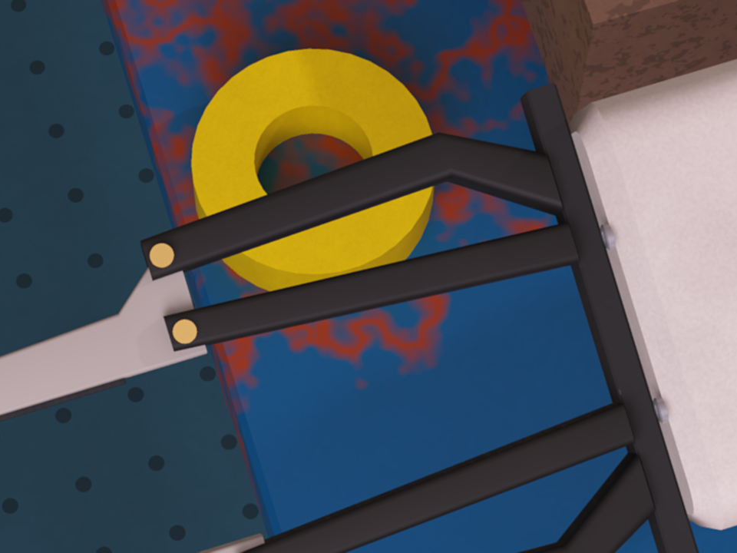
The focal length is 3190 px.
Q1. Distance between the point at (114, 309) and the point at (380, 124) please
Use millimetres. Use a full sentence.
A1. The point at (114, 309) and the point at (380, 124) are 1001 mm apart.

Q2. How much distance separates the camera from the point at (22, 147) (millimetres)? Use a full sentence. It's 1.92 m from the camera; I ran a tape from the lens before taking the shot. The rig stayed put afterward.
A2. The distance between the lens and the point at (22, 147) is 1920 mm.

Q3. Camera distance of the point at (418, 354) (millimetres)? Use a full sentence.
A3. The range from the camera to the point at (418, 354) is 874 mm.

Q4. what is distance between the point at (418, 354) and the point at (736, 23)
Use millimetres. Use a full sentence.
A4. Measured point to point, the point at (418, 354) and the point at (736, 23) are 125 mm apart.

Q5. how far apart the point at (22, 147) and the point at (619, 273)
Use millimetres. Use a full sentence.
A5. Taking depth into account, the point at (22, 147) and the point at (619, 273) are 1332 mm apart.

